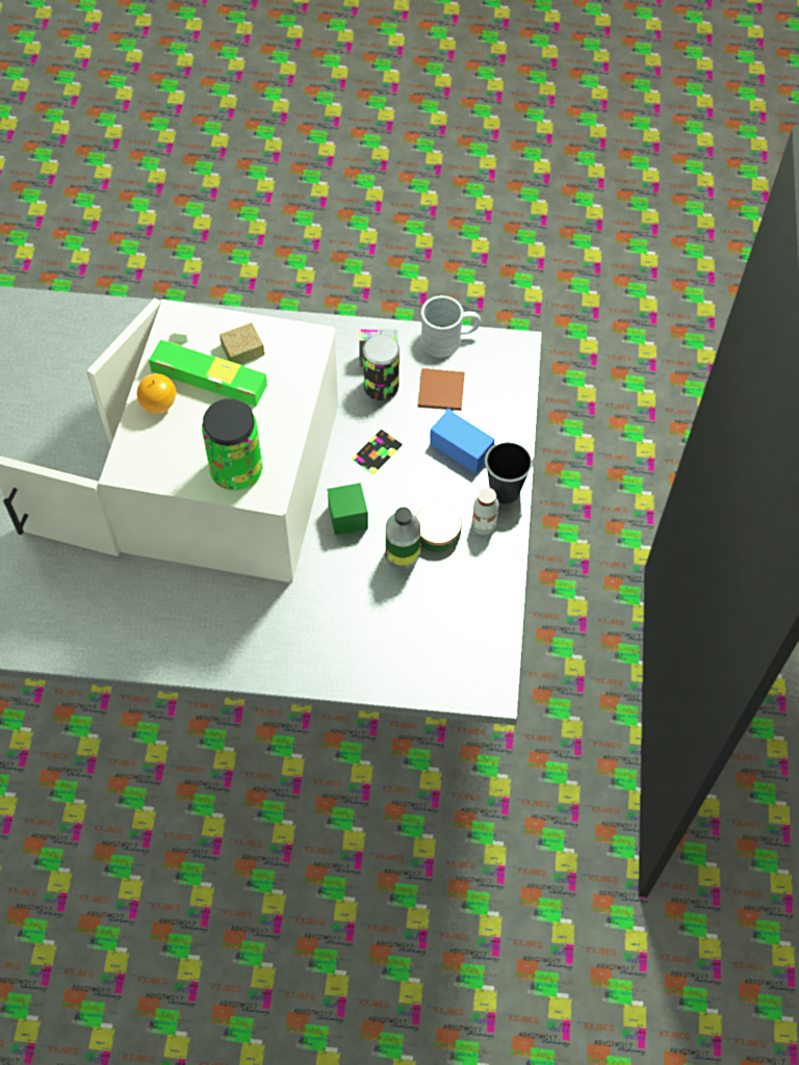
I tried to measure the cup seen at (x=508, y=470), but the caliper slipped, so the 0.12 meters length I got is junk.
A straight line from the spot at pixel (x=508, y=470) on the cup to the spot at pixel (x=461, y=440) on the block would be 0.1 meters long.
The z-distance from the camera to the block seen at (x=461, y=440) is 2.58 meters.
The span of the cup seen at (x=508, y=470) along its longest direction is 0.11 meters.
